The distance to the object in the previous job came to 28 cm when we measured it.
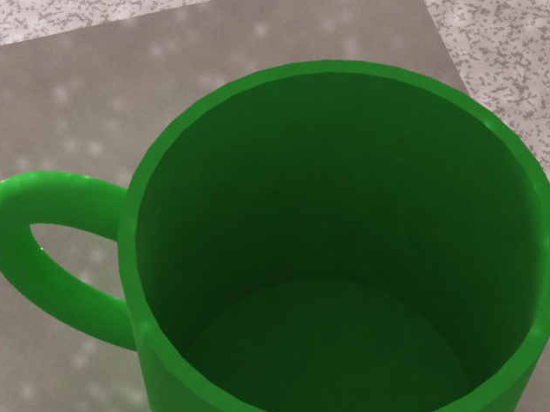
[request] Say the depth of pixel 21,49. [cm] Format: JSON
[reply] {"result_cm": 31.7}
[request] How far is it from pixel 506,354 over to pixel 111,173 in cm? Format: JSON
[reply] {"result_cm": 12.1}
